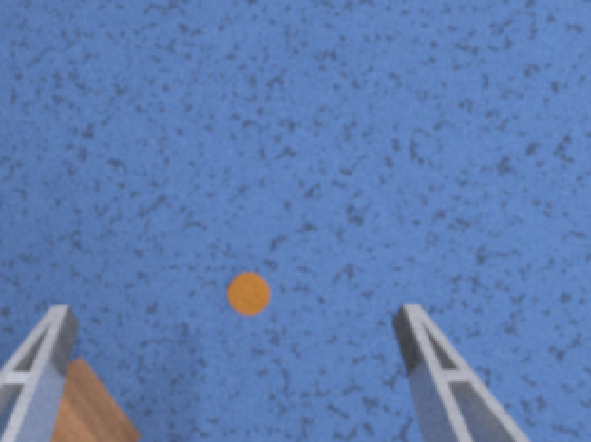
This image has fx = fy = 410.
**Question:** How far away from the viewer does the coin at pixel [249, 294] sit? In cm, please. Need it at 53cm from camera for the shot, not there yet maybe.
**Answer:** About 22.5cm.

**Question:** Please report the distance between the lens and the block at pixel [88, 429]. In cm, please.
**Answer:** The block at pixel [88, 429] sits about 18.8cm away.

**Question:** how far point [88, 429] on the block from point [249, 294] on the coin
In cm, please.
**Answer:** About 10.3cm, straight-line.

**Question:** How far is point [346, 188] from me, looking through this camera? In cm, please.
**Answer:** Around 23.1cm.

